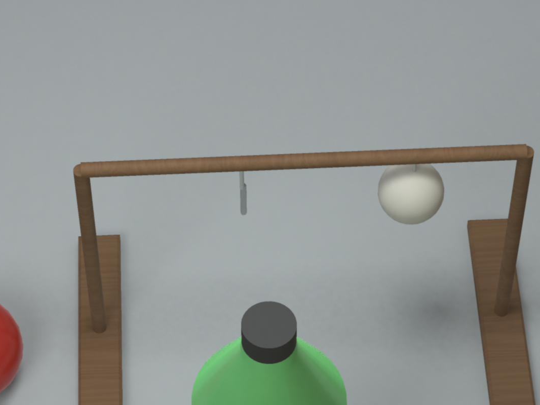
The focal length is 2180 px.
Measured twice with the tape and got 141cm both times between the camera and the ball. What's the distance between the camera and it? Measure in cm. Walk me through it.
Distance = 141.0 cm (from the question)
There's nothing to calculate: the depth is 141.0 cm.
